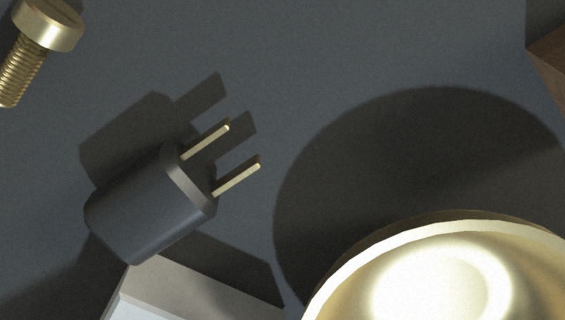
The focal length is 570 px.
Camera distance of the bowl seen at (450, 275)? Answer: I'd estimate 16.6 centimeters.
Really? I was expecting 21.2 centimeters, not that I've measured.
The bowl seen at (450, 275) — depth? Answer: Roughly 16.6 centimeters.
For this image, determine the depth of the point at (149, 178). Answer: Looks like 13.9 centimeters.
